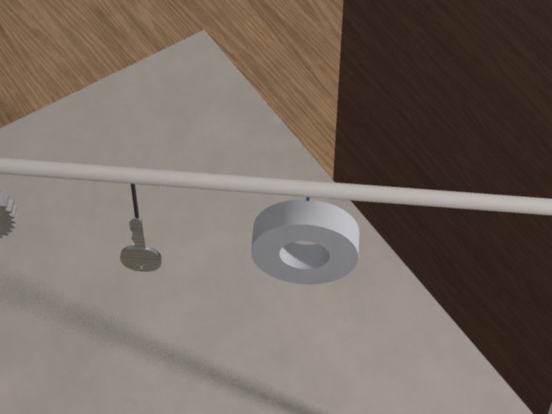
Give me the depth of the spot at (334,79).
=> The spot at (334,79) has a depth from the camera of 275.2cm.
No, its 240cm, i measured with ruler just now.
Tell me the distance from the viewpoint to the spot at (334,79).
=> The spot at (334,79) is at a depth of 240cm.
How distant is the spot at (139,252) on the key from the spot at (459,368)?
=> Straight-line distance, the spot at (139,252) on the key to the spot at (459,368): 39cm.
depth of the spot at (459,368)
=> Measured from the camera, the spot at (459,368) is 115.6cm away.
